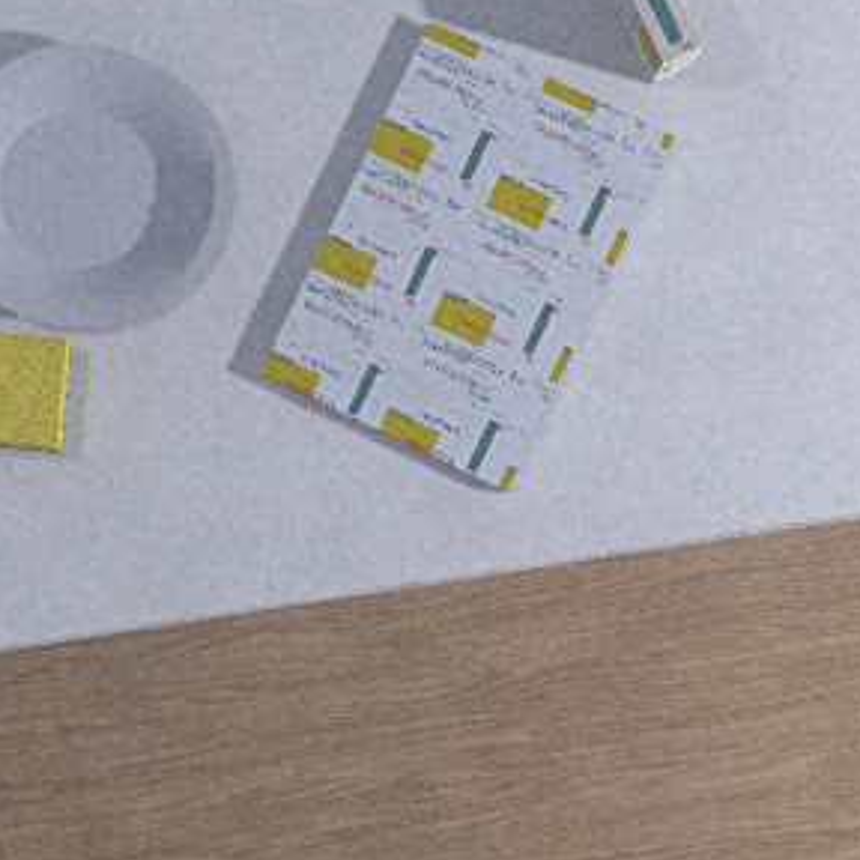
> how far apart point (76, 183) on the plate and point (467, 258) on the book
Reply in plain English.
0.24 m
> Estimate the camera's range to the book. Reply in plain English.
I'd estimate 2.51 m.
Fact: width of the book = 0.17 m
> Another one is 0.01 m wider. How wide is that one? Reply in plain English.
It works out to 0.18 m.
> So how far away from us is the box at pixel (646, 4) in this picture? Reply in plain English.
The depth is 2.53 m.
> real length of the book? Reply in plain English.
It's 0.25 m long.
